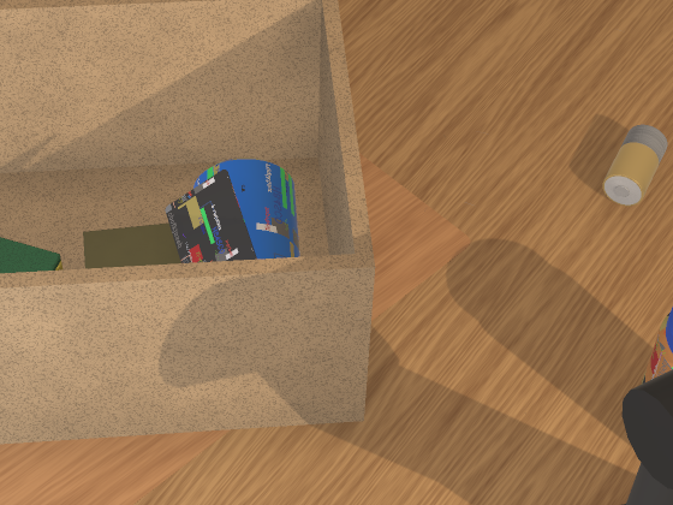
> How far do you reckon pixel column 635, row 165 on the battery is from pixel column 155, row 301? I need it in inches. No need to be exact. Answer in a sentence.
Measured in 3D, the distance from pixel column 635, row 165 on the battery to pixel column 155, row 301 is 17 in.
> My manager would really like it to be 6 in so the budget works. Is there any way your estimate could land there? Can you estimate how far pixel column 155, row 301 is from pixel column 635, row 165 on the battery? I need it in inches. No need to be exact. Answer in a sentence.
In the real scene, pixel column 635, row 165 on the battery and pixel column 155, row 301 are separated by 17 in, point to point.
